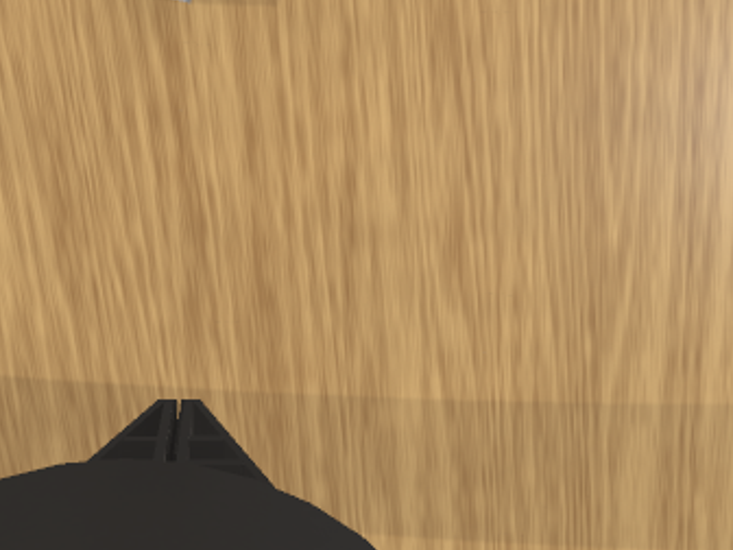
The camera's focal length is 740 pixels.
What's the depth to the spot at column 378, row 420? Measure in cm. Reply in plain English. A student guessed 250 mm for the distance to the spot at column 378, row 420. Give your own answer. It's roughly 44.5 cm from the lens.
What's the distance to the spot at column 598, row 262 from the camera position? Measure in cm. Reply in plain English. That's 43.4 cm.
